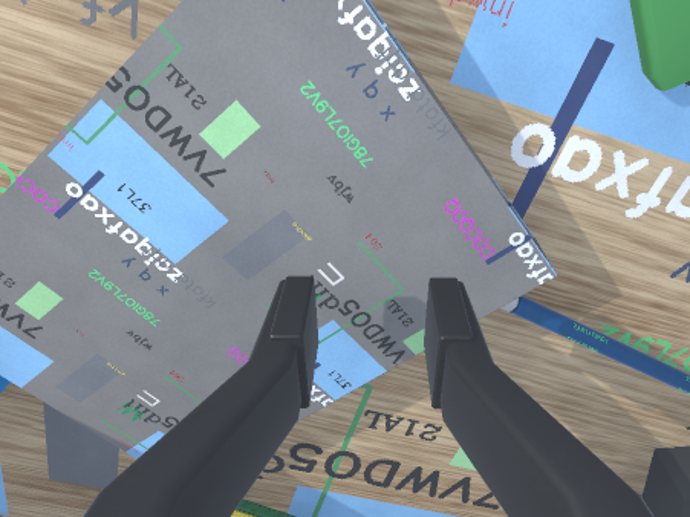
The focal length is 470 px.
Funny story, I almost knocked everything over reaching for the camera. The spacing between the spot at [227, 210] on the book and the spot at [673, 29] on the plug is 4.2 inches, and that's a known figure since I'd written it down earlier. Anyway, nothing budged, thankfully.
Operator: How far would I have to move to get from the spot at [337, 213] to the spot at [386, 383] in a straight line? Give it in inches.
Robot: about 3.1 inches
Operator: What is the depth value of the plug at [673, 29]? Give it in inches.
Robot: about 3.8 inches
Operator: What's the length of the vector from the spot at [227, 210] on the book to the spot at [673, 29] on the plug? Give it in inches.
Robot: 4.2 inches
